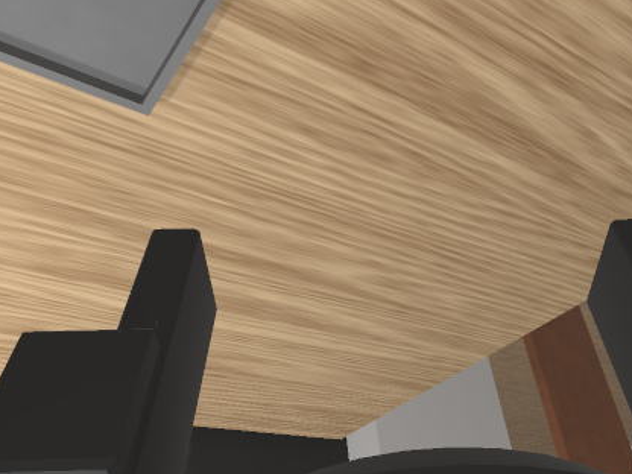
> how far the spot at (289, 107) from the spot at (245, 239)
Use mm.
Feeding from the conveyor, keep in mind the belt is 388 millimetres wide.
155 millimetres
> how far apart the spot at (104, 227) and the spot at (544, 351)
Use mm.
1936 millimetres
